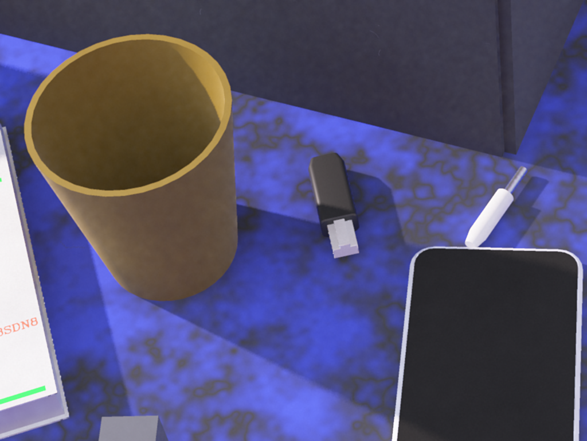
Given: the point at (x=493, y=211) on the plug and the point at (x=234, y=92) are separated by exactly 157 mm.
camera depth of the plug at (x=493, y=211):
728 mm.
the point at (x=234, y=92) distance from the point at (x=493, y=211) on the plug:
157 mm.
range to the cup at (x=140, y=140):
740 mm.
